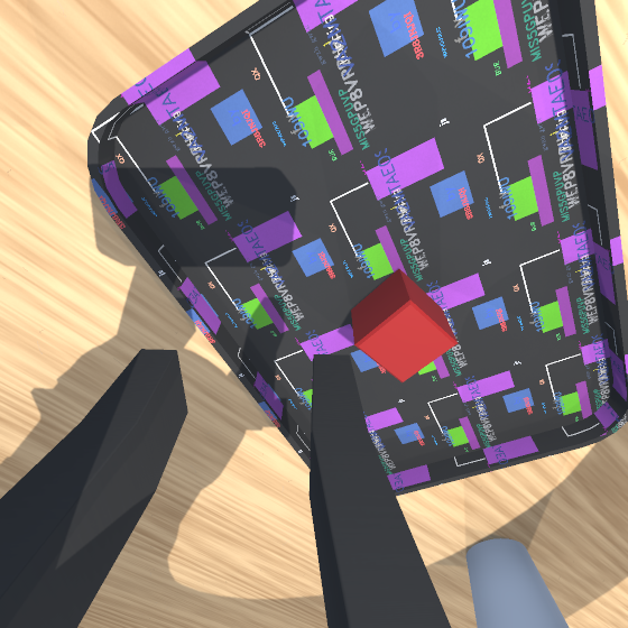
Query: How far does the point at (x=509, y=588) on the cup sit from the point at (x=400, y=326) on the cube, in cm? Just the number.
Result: 26.6
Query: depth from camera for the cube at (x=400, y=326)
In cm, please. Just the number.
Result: 18.3
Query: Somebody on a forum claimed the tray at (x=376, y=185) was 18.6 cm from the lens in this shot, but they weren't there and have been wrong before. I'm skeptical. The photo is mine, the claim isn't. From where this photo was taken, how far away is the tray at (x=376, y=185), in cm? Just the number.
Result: 18.4
